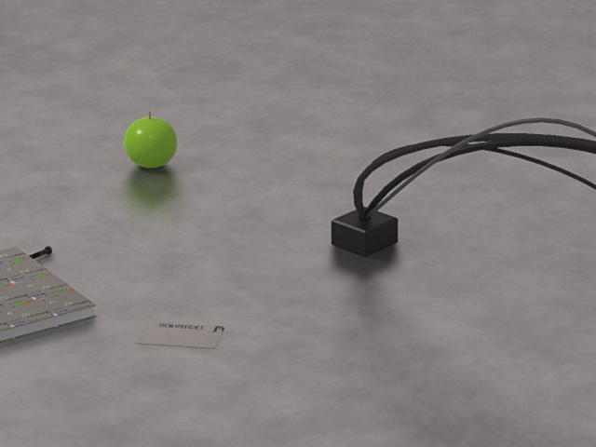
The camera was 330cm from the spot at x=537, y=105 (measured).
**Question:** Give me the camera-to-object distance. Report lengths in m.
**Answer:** From what you told me, 3.3 m.

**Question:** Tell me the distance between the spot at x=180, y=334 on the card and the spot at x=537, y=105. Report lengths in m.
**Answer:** 0.82 m

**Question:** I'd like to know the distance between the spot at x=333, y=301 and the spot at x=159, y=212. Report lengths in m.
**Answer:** Straight line: 0.33 m.

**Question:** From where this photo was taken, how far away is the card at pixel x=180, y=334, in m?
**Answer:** 2.67 m.

